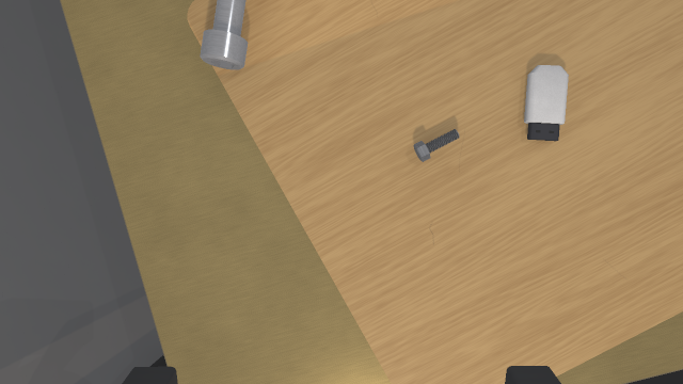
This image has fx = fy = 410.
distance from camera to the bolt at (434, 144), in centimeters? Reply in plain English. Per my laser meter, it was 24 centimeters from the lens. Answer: Relative to the camera, the bolt at (434, 144) sits at a depth of 24 centimeters.
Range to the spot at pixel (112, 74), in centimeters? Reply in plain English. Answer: The distance from the camera to the spot at pixel (112, 74) is 26 centimeters.
